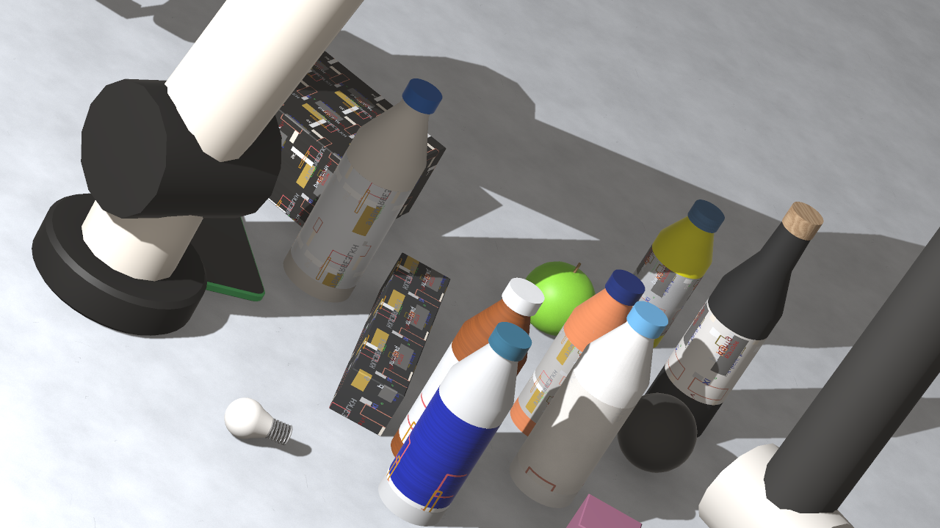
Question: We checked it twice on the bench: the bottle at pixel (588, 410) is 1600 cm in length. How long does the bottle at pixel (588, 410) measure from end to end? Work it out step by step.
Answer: 1600 cm can't be right, so I'll go by the picture.
Depth ≈ 249.0 cm
Edge pixels: (531, 498), (655, 306)
Size in the image = √((655 - 531)² + (498 - 306)²) = 229 px
Focal length ≈ 3150 px
Real size = depth × size in the image / focal length = 249.0 × 229 / 3150 = 18.1 cm
